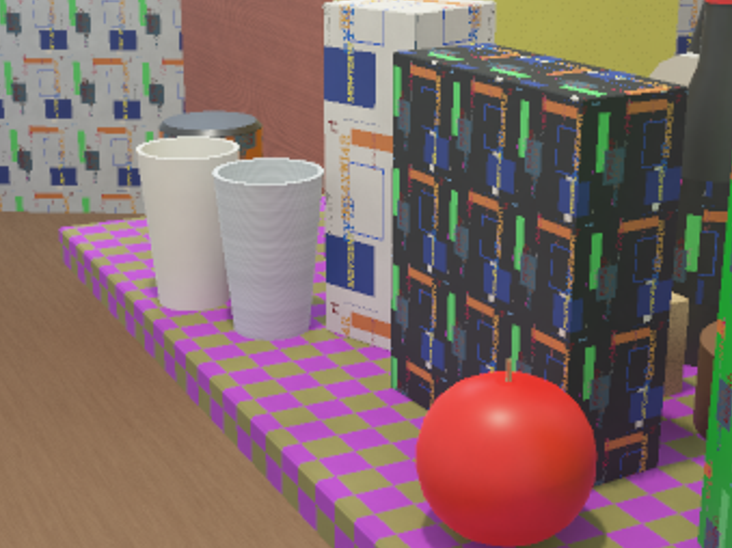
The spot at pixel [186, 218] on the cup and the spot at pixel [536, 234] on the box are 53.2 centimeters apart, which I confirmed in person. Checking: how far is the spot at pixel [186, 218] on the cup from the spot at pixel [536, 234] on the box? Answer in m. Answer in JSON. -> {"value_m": 0.532}
